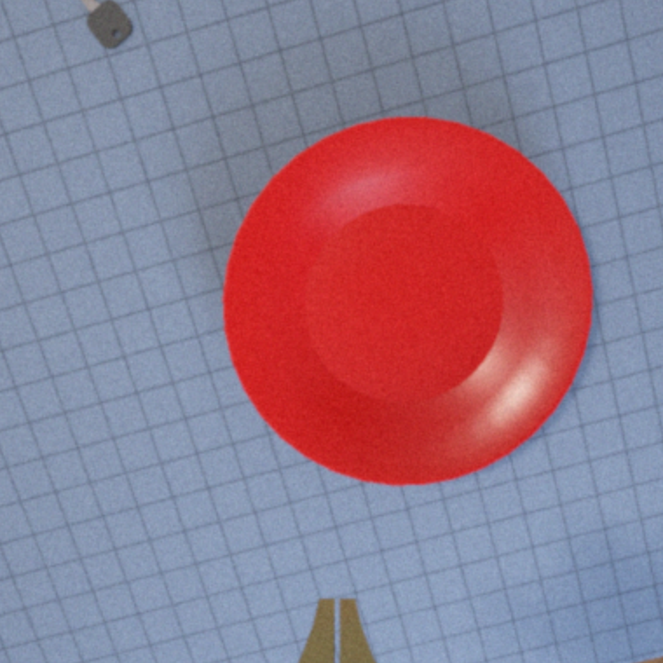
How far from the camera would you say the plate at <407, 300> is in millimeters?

384 millimeters

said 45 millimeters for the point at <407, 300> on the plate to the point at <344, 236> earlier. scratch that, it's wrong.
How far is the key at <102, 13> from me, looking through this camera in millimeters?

368 millimeters

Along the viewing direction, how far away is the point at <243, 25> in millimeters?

370 millimeters

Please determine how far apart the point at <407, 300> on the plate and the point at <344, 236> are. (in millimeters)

46 millimeters

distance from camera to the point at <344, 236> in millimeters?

379 millimeters

